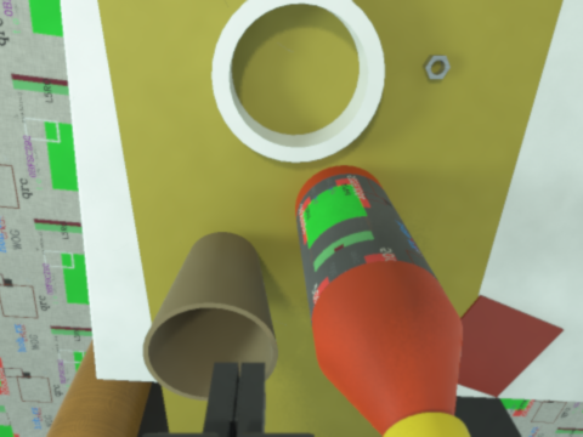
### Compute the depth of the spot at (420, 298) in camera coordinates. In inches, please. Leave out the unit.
6.7

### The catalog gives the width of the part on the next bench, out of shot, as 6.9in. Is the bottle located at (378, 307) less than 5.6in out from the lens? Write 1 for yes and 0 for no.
0

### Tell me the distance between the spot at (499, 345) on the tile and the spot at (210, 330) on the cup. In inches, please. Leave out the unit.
9.8

